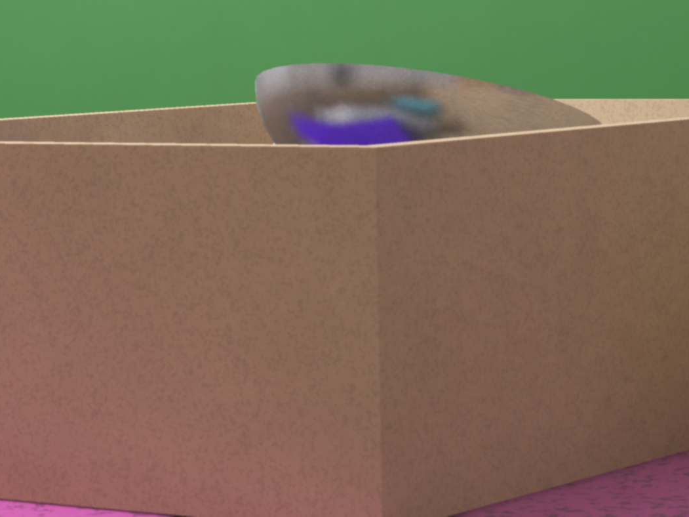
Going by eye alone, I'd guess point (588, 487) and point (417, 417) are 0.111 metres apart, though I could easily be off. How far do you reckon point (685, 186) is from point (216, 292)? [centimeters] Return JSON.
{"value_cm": 21.3}
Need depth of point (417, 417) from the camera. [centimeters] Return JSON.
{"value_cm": 99.3}
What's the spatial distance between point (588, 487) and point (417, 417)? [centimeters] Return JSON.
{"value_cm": 9.9}
